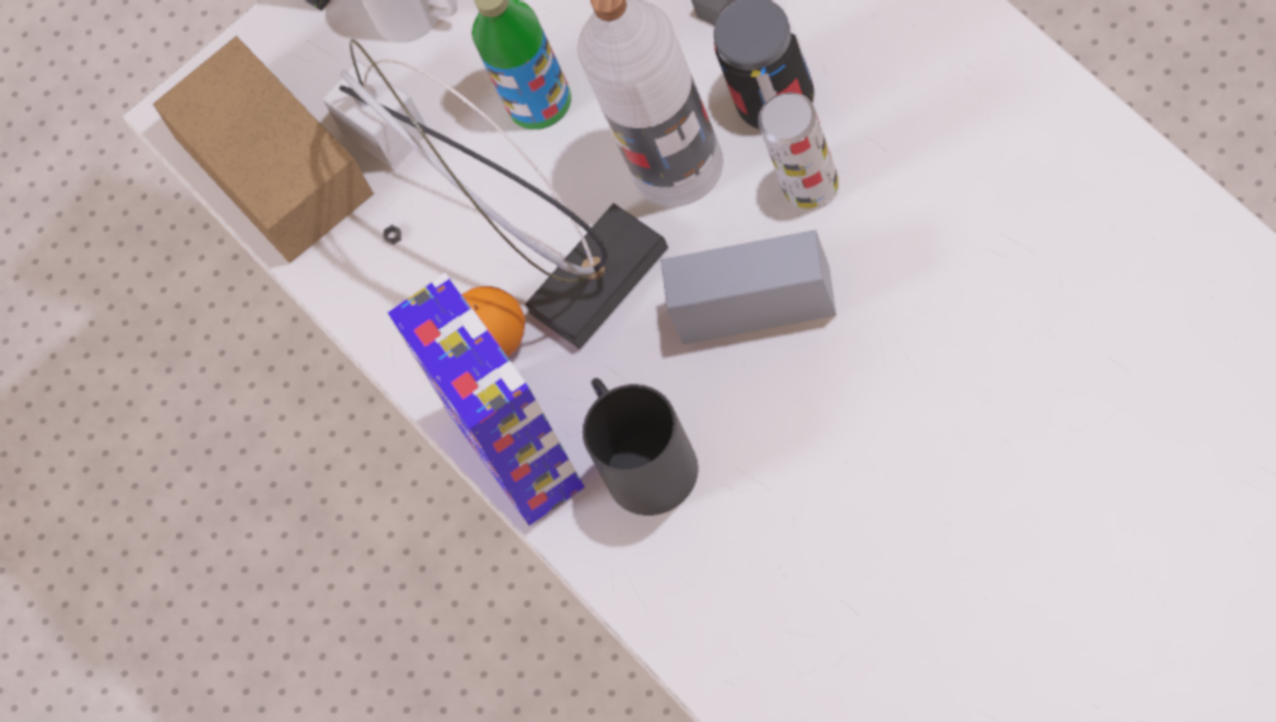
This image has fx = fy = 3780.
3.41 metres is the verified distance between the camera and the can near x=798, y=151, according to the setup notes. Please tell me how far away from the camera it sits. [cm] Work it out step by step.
Distance ≈ 341.0 cm (from the question)
So the depth is 341.0 cm.
